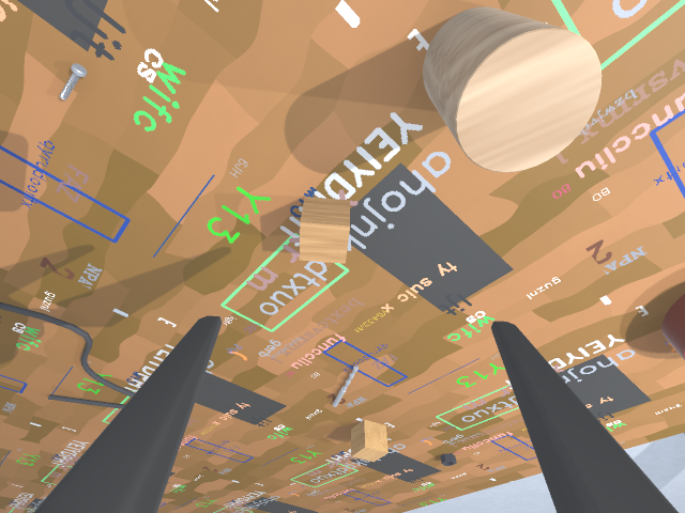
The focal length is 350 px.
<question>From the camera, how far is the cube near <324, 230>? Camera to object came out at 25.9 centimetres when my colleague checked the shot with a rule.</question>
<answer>25.9 centimetres</answer>
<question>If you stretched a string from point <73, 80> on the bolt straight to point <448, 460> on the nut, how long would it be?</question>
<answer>68.5 centimetres</answer>
